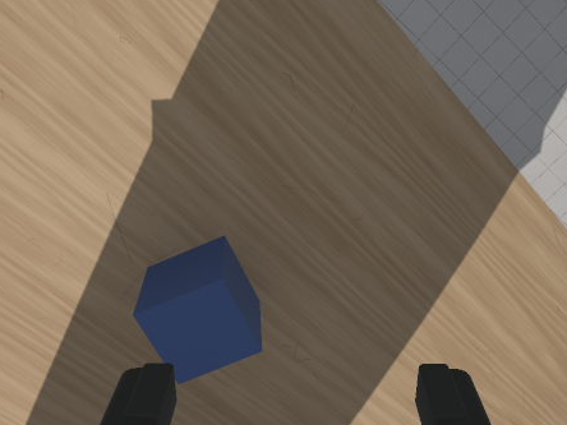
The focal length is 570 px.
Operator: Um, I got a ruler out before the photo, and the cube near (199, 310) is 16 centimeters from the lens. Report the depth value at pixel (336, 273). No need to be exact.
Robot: around 19 centimeters
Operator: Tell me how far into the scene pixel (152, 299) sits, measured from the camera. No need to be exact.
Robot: around 16 centimeters
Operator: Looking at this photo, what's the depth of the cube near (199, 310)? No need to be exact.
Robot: 16 centimeters
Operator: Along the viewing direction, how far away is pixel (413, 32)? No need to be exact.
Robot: around 16 centimeters
